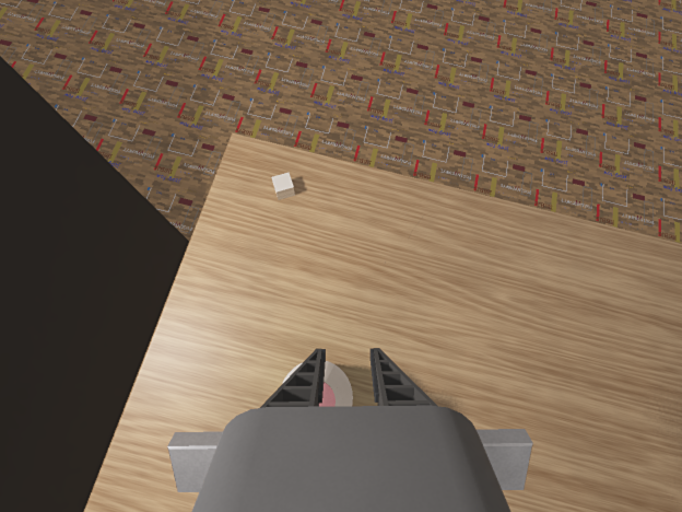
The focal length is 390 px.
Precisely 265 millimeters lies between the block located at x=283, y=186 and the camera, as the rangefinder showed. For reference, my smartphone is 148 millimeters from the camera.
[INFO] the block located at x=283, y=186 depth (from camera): 265 millimeters
